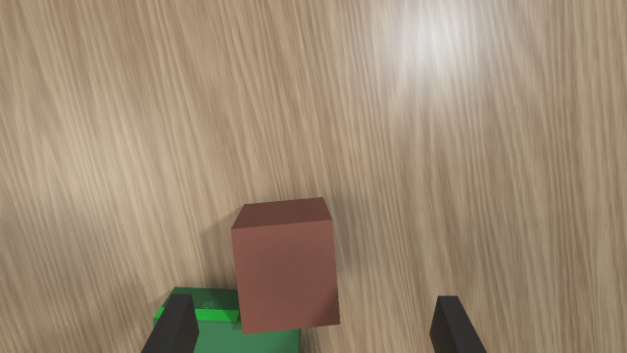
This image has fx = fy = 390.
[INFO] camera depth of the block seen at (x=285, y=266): 143 millimetres.
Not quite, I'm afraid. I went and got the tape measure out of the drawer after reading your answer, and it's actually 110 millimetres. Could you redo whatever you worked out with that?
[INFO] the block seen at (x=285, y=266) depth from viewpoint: 110 millimetres.
